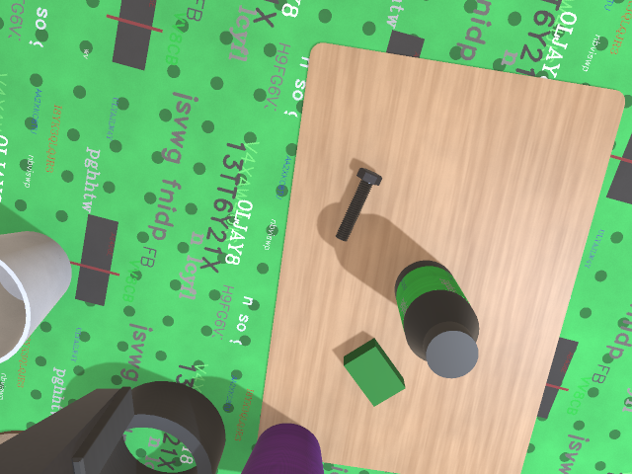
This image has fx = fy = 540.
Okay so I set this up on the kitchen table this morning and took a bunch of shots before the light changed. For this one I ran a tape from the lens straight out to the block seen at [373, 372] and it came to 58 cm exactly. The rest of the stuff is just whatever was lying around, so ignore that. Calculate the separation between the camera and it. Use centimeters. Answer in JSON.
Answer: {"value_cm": 58}
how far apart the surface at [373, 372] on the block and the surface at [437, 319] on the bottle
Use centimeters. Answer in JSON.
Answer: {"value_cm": 16}
